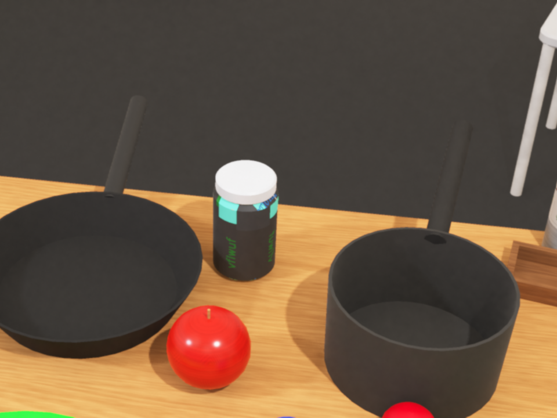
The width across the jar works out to 65 millimetres.
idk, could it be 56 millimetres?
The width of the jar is 65 millimetres.
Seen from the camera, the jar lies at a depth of 980 millimetres.
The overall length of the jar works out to 126 millimetres.
